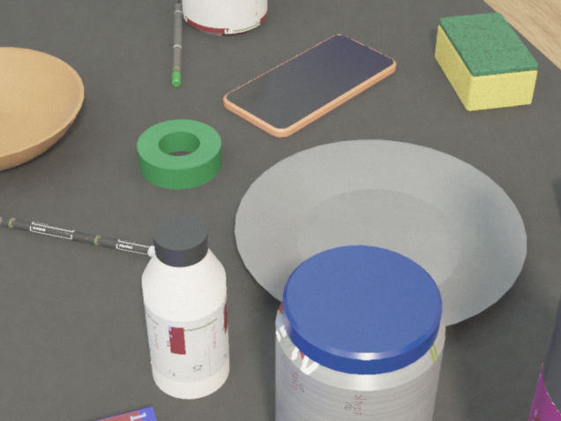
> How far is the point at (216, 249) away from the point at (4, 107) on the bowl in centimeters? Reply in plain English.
Straight-line distance, the point at (4, 107) on the bowl to the point at (216, 249): 24.8 cm.
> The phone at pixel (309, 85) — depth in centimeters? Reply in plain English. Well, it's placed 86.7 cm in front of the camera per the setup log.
Seen from the camera, the phone at pixel (309, 85) lies at a depth of 86.7 cm.
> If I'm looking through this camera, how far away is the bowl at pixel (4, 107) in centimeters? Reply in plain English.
The bowl at pixel (4, 107) is at a depth of 84.5 cm.
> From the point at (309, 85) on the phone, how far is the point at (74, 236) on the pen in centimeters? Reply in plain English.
In the real scene, the point at (309, 85) on the phone and the point at (74, 236) on the pen are separated by 25.7 cm, point to point.
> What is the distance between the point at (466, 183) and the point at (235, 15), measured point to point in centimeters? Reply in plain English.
Between the point at (466, 183) and the point at (235, 15), the distance is 29.3 cm.
